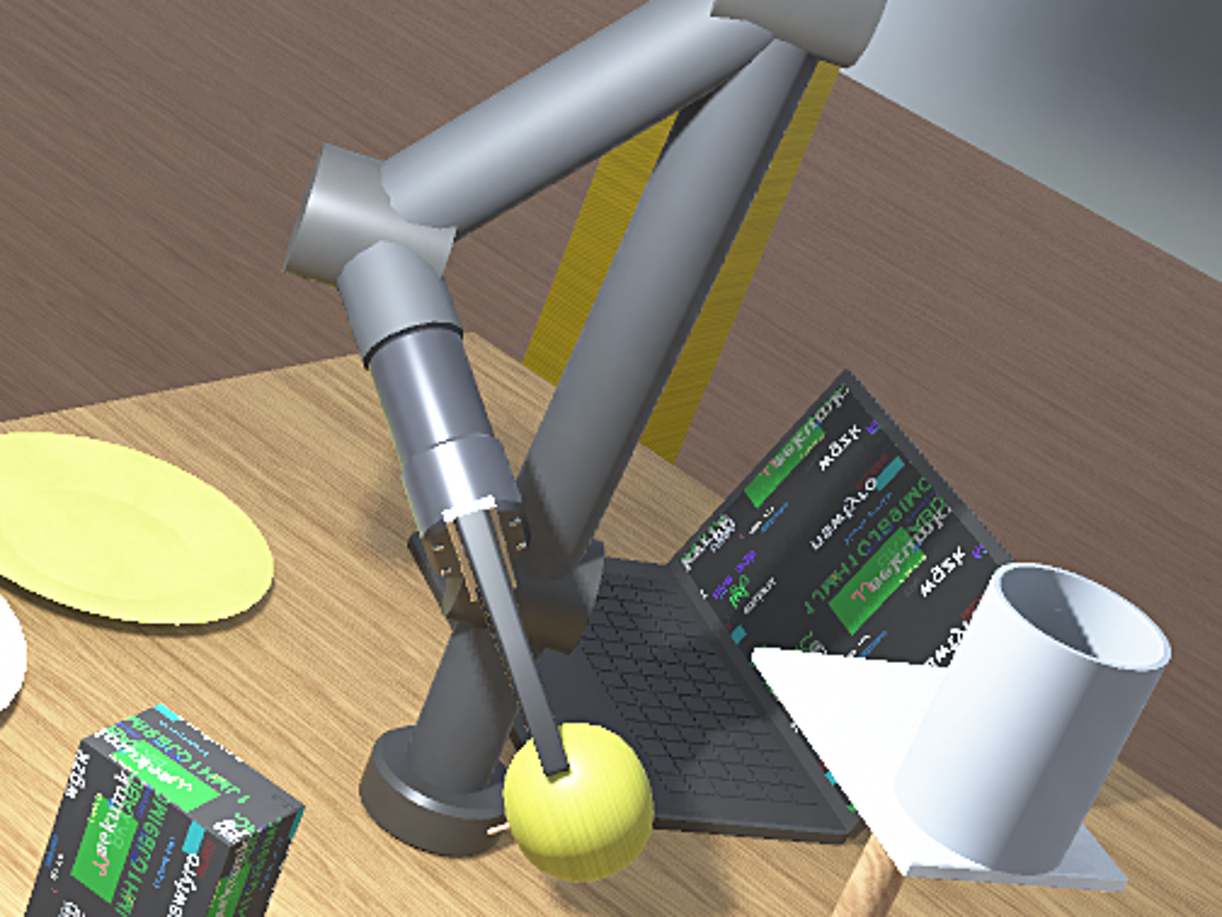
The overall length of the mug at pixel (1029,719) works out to 12.9 cm.
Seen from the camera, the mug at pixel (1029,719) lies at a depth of 109 cm.
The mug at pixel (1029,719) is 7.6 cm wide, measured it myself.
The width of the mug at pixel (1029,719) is 7.6 cm.
